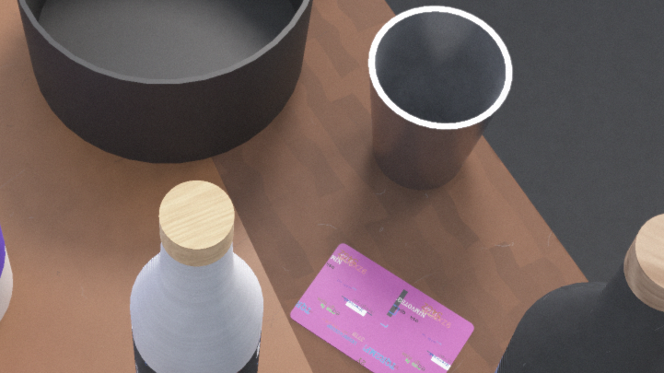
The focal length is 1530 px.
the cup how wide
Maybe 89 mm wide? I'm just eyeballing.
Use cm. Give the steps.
Depth ≈ 80.6 cm
Opposite edges: (369, 58), (484, 130)
Apparent span = √((484 − 369)² + (130 − 58)²) = 136 px
Actual span = depth × apparent span / focal length = 80.6 × 136 / 1530 = 7.2 cm
